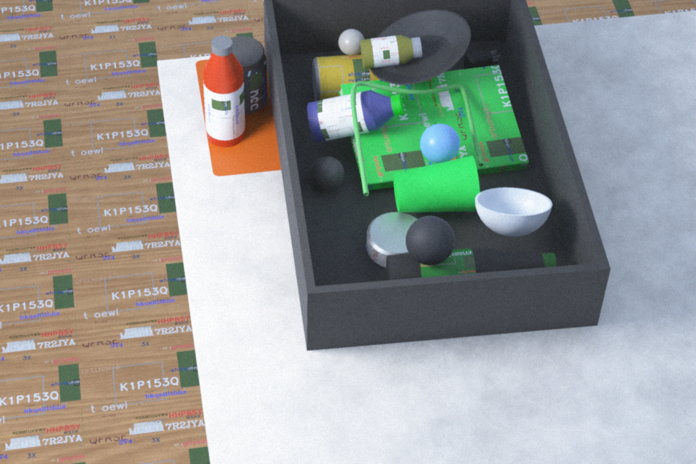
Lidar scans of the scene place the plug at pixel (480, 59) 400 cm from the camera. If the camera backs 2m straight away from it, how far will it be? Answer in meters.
Going by the figure you gave, it's 6m.
